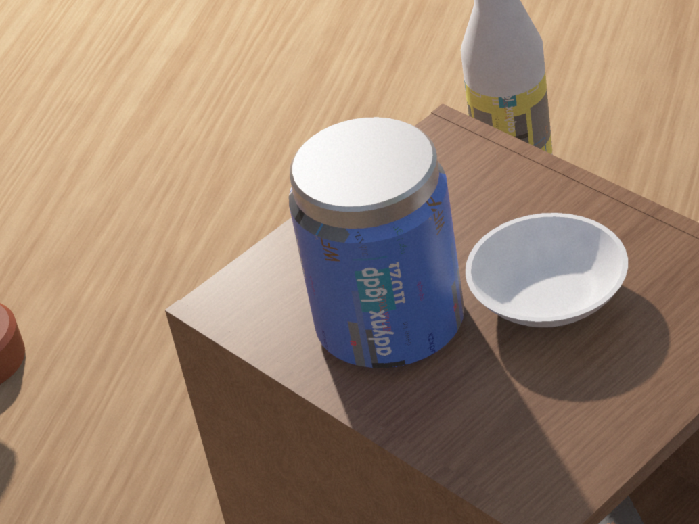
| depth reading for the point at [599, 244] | 1031mm. |
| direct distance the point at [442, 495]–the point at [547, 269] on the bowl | 163mm. |
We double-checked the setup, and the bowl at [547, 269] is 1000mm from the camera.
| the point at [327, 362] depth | 976mm. |
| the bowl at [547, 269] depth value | 1000mm. |
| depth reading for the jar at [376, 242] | 902mm. |
